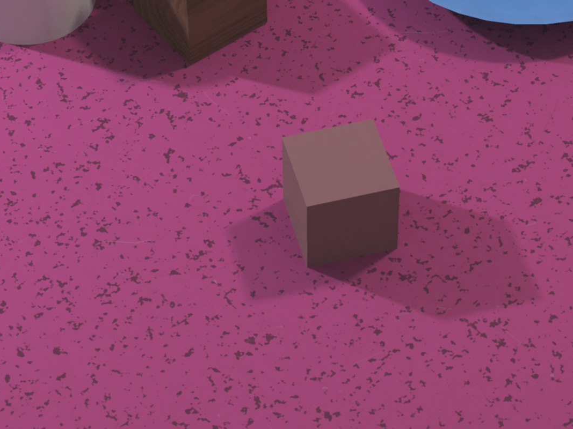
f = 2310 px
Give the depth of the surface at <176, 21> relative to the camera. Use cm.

~123.5 cm

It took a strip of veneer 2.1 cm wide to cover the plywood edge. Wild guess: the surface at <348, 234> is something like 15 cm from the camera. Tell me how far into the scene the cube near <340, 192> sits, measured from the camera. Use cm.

~112.6 cm

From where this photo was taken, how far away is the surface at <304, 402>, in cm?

~110.3 cm

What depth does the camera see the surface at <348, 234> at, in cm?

~114.6 cm

